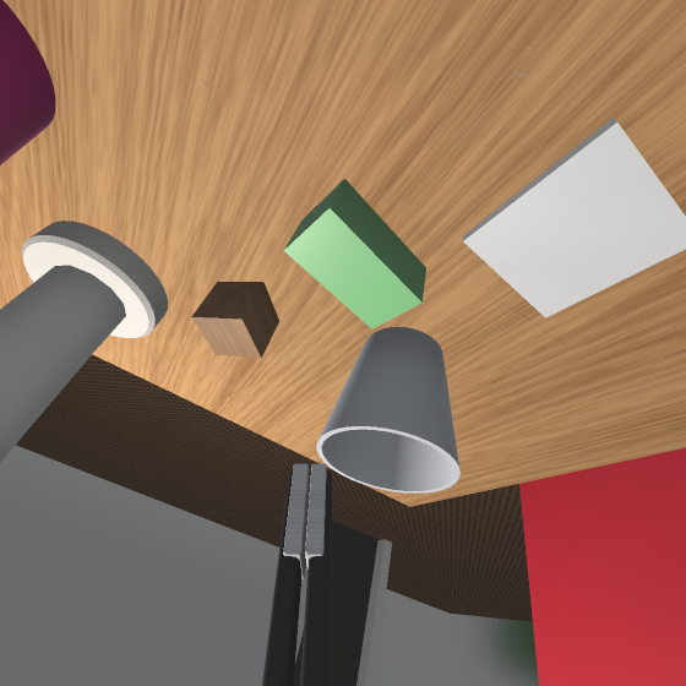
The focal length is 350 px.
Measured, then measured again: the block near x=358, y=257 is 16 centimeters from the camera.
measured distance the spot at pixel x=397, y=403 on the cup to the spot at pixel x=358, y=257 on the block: 7 centimeters
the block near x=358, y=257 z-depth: 16 centimeters
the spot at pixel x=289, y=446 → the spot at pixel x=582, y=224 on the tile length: 35 centimeters
